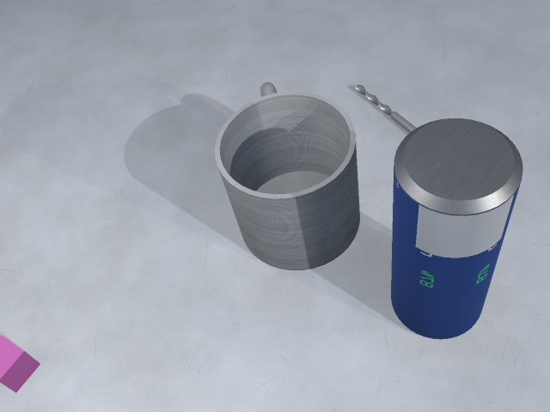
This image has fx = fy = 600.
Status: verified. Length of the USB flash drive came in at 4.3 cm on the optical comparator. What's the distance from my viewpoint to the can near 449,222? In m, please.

About 0.247 m.

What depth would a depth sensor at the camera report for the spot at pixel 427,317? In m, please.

About 0.322 m.

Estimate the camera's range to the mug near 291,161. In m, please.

About 0.42 m.

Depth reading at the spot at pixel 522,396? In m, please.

About 0.321 m.

